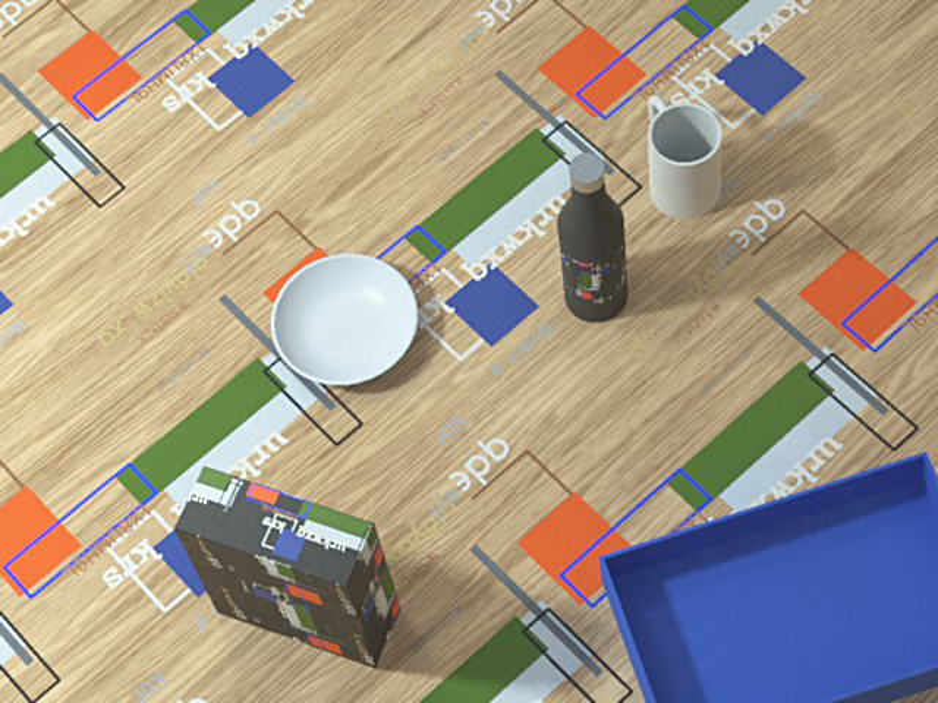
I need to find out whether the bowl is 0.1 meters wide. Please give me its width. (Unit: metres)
Maybe 0.13 meters.
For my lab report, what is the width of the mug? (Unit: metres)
Close to 0.06 meters.
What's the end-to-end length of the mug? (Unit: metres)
0.11 meters, roughly.
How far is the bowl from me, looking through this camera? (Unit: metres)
It's roughly 2.22 meters from the lens.
